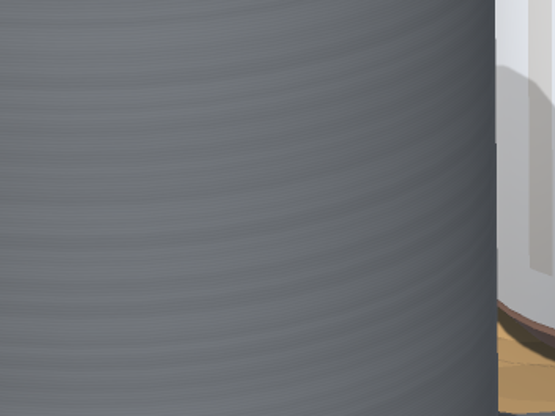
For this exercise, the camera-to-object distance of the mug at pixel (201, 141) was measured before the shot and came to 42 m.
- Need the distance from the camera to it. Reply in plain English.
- It looks closer to 42.5 centimetres, so I'd double-check that 42 m.
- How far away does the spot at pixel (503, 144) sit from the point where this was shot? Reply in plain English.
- Close to 57.1 centimetres.
